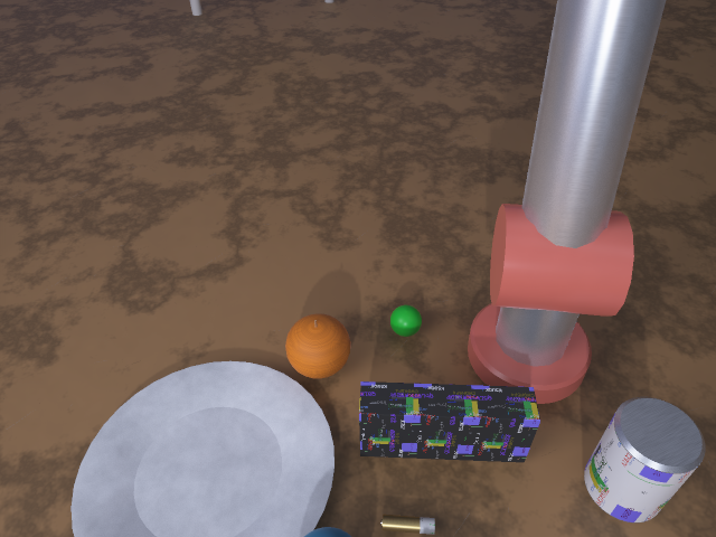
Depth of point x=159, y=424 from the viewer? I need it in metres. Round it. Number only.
0.61

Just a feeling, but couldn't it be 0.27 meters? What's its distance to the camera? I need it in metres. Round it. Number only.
0.61

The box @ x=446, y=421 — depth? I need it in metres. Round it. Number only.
0.53

